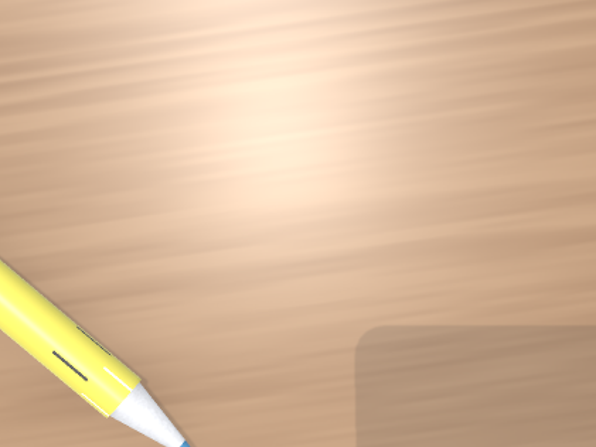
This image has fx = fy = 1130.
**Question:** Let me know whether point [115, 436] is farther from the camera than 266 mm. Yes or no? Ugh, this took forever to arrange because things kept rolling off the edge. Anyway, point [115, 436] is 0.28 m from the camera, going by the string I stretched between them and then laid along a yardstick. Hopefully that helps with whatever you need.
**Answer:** Yes.

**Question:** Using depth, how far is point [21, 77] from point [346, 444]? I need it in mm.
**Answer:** 118 mm.

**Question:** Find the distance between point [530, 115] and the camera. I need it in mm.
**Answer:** 267 mm.

